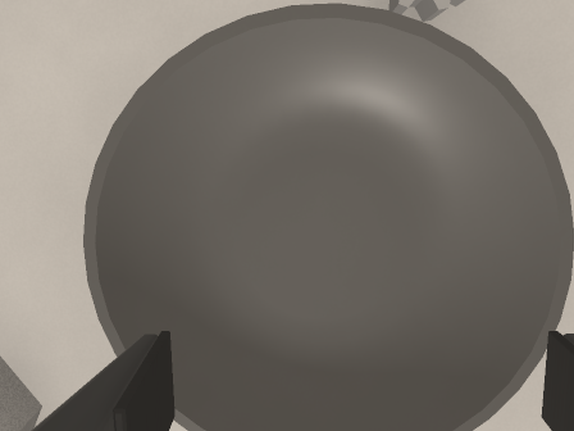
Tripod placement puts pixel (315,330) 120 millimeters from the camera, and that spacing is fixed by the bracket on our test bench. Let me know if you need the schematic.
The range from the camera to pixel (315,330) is 120 millimeters.
